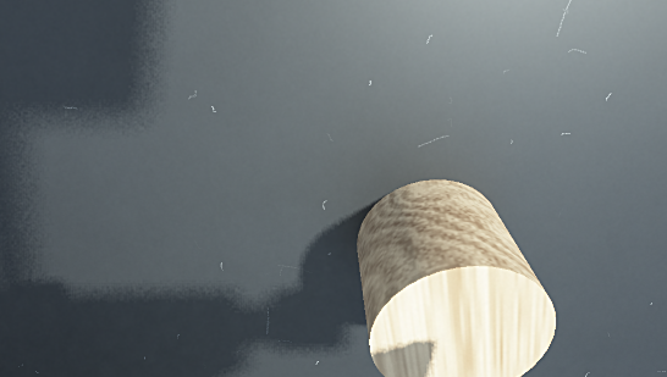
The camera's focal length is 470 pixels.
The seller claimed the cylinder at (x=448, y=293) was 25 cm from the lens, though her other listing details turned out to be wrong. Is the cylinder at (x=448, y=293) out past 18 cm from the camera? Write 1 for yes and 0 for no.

0

